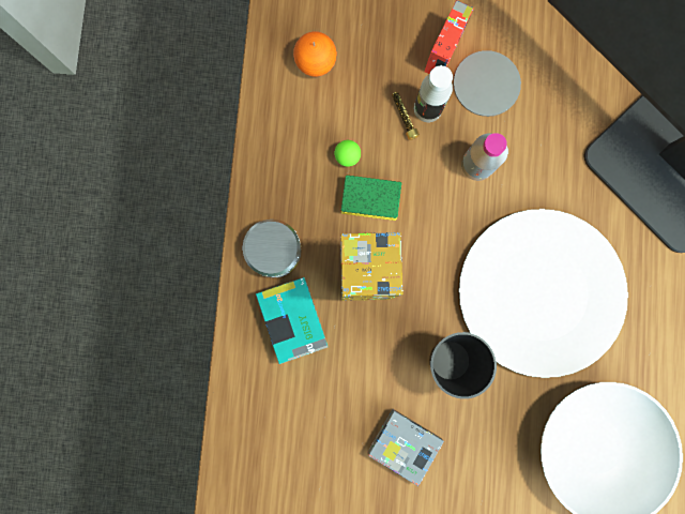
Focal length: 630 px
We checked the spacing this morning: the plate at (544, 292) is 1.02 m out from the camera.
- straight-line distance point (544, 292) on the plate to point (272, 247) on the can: 0.44 m
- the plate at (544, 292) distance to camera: 1.02 m
